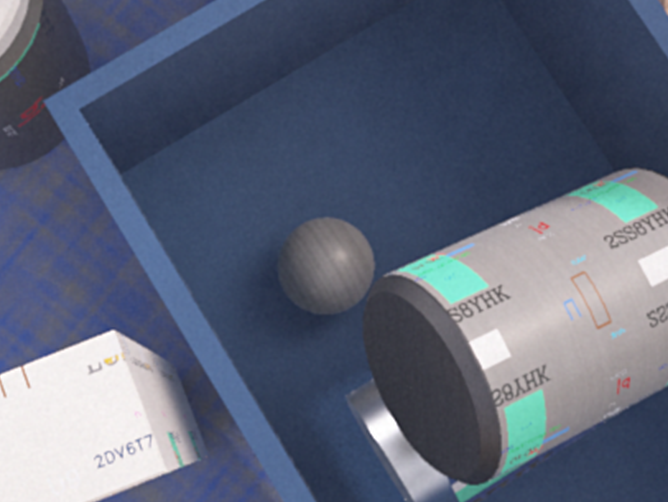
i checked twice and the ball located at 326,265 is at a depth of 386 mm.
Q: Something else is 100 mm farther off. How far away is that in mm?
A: 486 mm
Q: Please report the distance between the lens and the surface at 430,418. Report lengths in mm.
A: 320 mm
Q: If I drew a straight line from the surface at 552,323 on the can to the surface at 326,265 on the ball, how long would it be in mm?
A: 99 mm
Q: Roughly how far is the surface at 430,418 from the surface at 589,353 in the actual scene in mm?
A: 42 mm
